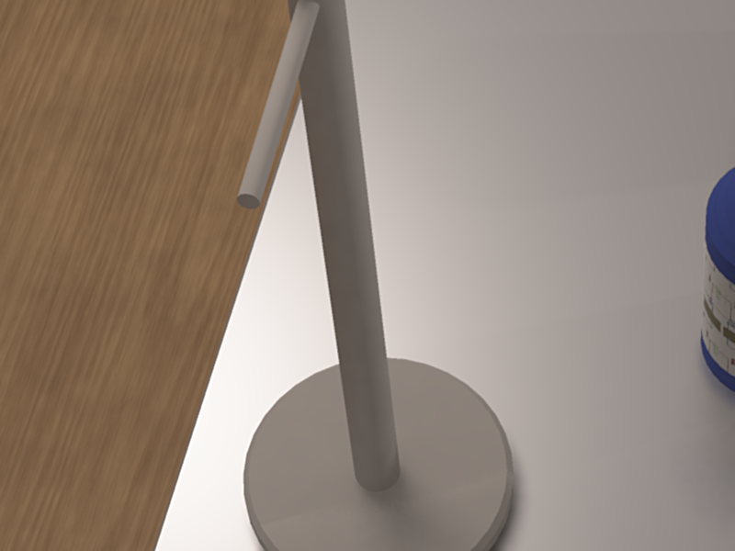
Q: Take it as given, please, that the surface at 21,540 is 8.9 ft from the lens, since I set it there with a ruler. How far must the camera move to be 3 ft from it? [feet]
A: 5.9
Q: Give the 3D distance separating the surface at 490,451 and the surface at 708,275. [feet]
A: 0.5
